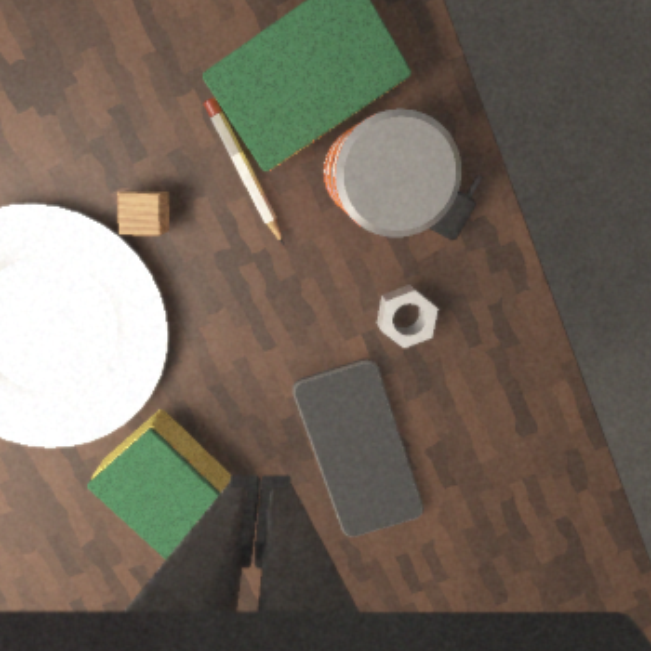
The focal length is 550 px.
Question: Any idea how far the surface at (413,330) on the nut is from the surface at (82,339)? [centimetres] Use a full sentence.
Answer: Measured point to point, the surface at (413,330) on the nut and the surface at (82,339) are 25.3 cm apart.

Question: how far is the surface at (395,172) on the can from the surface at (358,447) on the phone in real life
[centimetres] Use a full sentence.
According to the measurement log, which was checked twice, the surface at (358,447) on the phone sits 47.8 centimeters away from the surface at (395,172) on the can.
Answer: The surface at (358,447) on the phone and the surface at (395,172) on the can are 47.8 cm apart.

